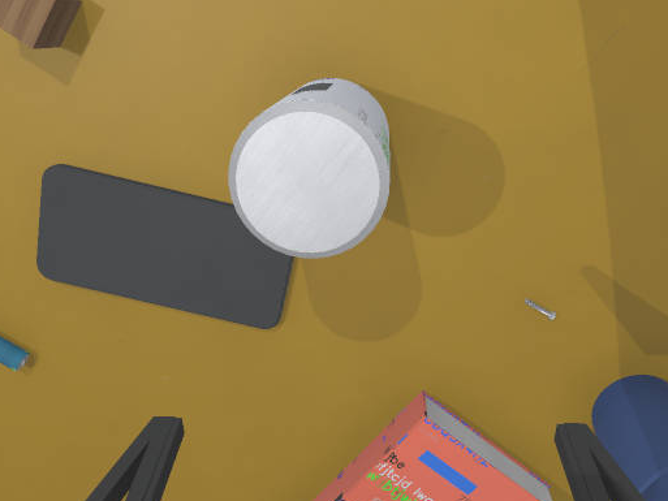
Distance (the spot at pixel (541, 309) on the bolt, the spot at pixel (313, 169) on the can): 0.207 meters
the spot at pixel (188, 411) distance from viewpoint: 0.44 meters
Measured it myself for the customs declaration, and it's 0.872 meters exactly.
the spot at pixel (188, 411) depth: 0.872 meters
